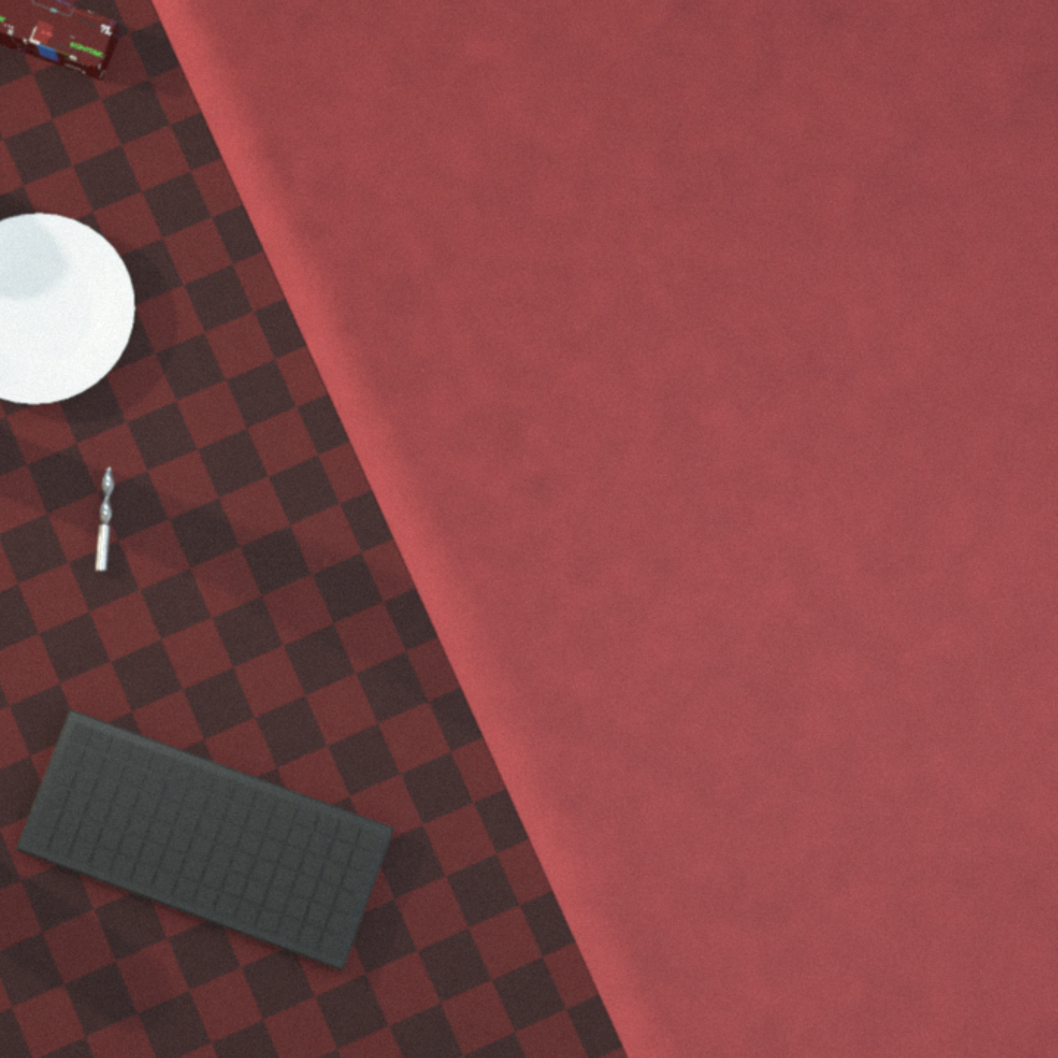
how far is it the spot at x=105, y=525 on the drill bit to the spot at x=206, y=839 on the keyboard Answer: 0.29m
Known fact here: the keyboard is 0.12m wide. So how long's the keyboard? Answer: 0.28m
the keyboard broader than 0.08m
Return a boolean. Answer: True
